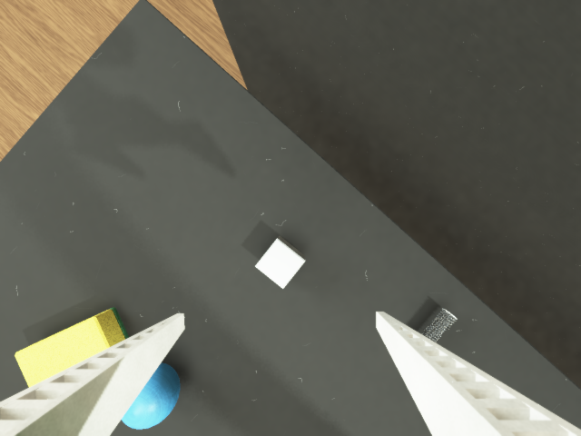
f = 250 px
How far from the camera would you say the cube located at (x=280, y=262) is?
Looks like 29.2 cm.
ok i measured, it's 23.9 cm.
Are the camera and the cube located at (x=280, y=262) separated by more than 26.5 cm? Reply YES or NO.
NO
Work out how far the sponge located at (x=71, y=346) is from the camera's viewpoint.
That's 25.1 cm.
